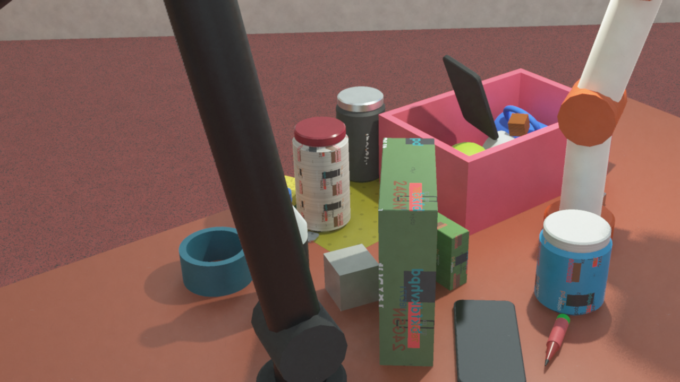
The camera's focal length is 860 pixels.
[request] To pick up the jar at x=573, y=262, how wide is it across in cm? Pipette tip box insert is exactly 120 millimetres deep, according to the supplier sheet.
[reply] 8.4 centimetres
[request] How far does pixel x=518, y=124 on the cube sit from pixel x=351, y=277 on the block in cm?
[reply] 41.7 centimetres
